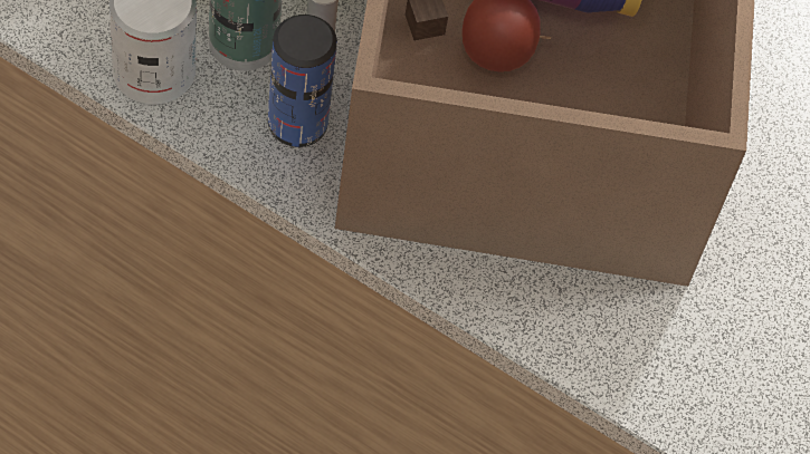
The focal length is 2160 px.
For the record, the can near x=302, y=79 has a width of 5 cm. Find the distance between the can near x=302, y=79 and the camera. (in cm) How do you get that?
True span ~ 5.0 cm, as given
Edges: (270, 78), (332, 82)
Span in the image = sqrt((332 - 270)**2 + (82 - 78)**2) = 62 px
Distance = focal length * true span / span in the image = 2160 * 5.0 / 62 = 174.2 cm
